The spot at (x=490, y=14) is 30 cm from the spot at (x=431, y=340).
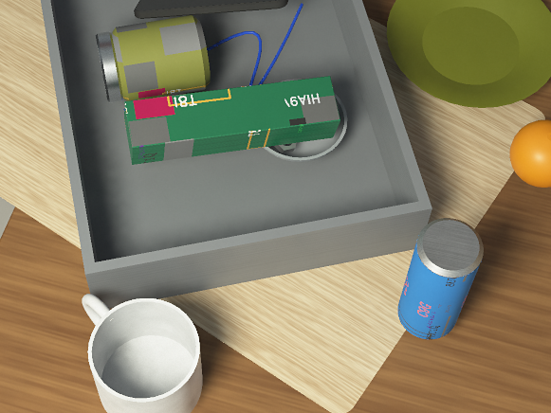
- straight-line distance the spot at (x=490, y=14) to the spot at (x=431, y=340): 30 cm.
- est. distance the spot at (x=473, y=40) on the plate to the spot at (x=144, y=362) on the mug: 38.2 cm.
